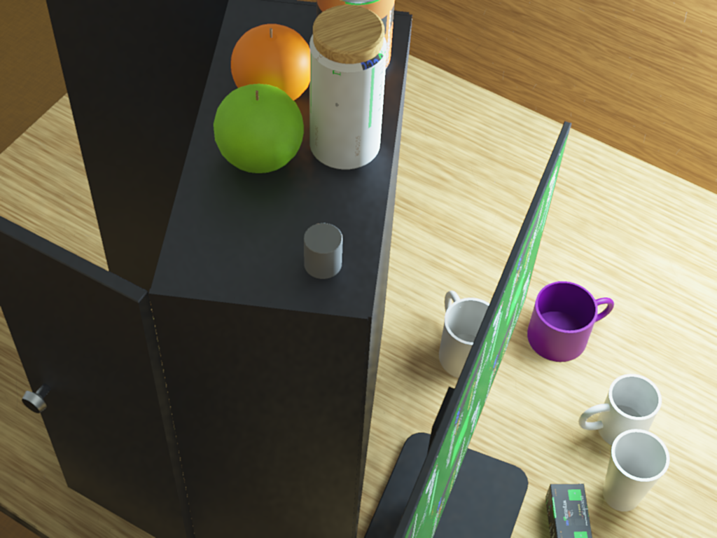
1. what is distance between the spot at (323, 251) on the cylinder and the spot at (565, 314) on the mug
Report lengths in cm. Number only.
76.7
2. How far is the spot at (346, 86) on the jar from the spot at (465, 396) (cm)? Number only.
31.2
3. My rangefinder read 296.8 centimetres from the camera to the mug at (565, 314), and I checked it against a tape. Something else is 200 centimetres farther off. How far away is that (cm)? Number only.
496.8
